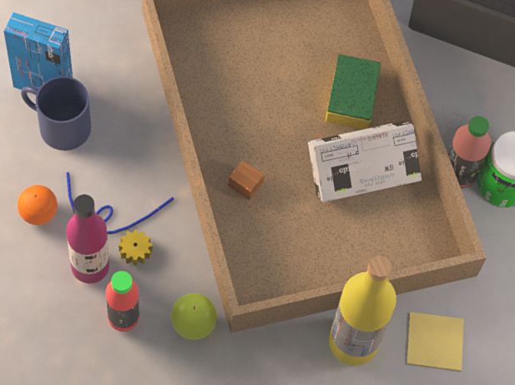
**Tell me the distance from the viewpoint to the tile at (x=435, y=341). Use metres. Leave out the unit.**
2.2

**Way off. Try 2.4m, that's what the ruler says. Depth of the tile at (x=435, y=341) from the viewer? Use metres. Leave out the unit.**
2.4

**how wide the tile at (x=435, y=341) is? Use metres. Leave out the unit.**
0.09

